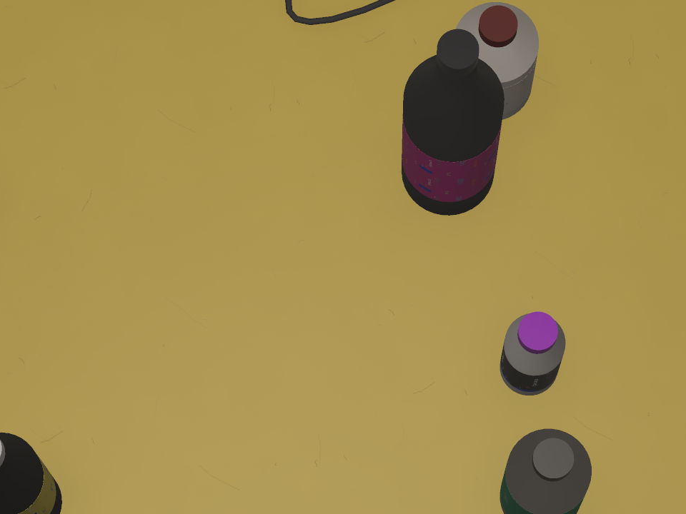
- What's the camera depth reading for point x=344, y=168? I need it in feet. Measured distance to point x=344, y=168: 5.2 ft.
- 5.2 ft
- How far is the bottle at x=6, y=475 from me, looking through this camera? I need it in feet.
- Approx. 4.6 ft
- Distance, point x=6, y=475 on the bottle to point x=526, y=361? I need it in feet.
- Approx. 1 ft
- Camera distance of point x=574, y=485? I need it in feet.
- Approx. 4.7 ft
